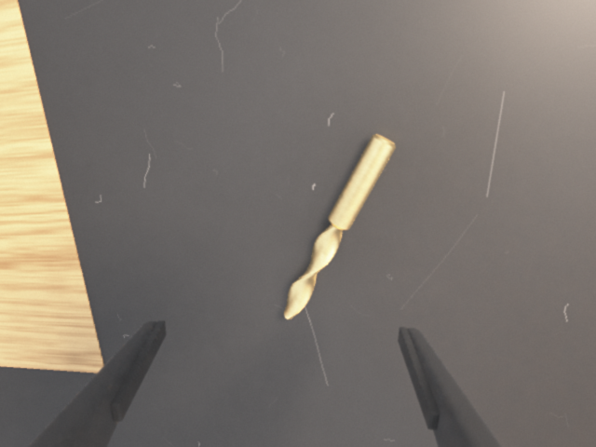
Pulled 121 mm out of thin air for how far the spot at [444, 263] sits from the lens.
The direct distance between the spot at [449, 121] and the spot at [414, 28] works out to 34 mm.
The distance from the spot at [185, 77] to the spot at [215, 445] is 180 mm.
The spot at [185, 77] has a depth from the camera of 170 mm.
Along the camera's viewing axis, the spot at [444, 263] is 168 mm out.
